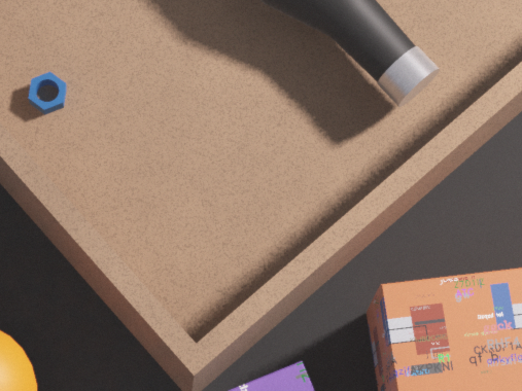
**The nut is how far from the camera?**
115.5 centimetres

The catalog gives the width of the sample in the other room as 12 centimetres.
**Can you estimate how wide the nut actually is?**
1.9 centimetres

